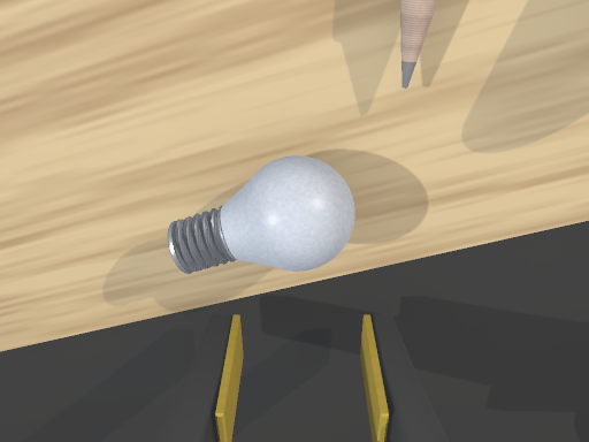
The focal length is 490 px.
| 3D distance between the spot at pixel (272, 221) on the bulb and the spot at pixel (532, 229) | 2.5 inches. |
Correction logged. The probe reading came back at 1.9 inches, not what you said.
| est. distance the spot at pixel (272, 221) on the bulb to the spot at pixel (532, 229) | 1.9 inches. |
